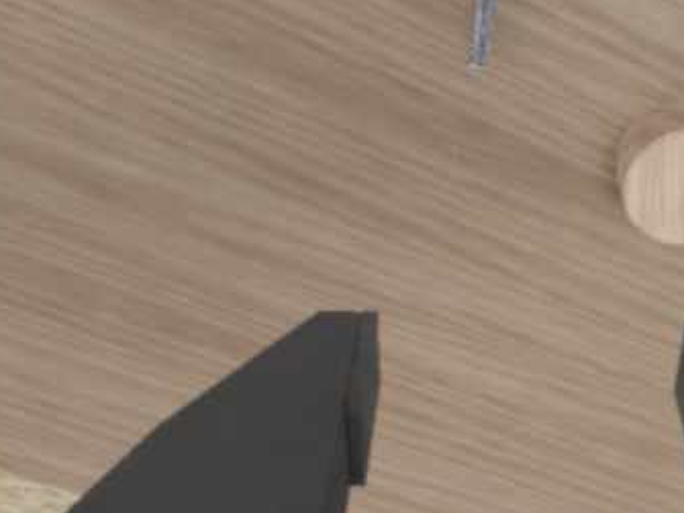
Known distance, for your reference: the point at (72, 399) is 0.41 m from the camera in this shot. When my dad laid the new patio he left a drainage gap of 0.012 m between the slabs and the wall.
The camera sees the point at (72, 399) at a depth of 0.41 m.
